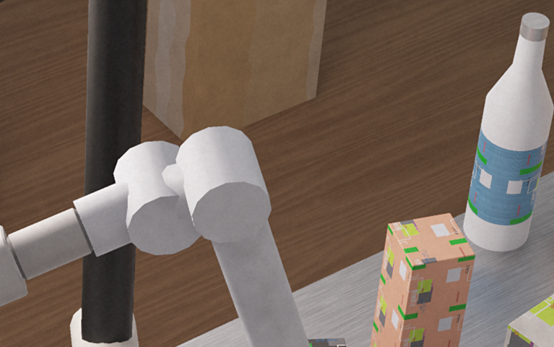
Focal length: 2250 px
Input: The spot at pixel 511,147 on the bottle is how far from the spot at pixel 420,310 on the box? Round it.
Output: approx. 0.3 m
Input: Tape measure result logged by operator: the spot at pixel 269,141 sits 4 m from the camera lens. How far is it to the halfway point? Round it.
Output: 2 m
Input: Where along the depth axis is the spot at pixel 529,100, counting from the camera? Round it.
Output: approx. 2.4 m
